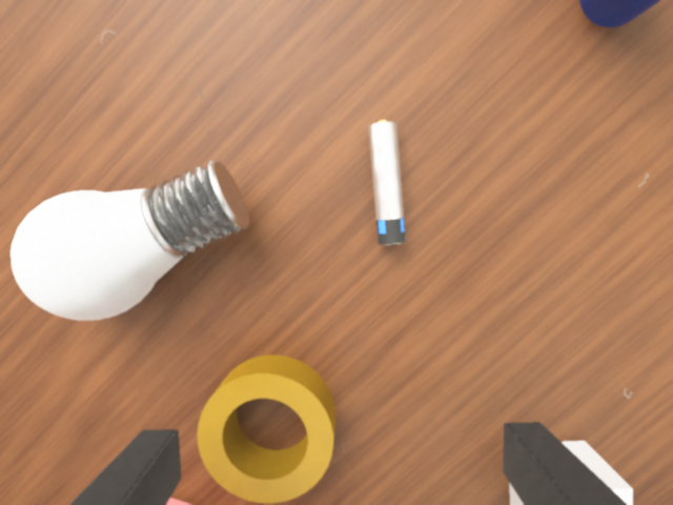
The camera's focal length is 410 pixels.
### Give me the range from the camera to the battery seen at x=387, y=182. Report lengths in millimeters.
Looks like 148 millimeters.

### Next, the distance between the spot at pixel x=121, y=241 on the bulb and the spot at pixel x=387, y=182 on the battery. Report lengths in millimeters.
My estimate is 90 millimeters.

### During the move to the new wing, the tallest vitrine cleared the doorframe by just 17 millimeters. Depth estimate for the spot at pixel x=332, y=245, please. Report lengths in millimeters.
Close to 162 millimeters.

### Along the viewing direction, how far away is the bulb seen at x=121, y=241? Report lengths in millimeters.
About 126 millimeters.

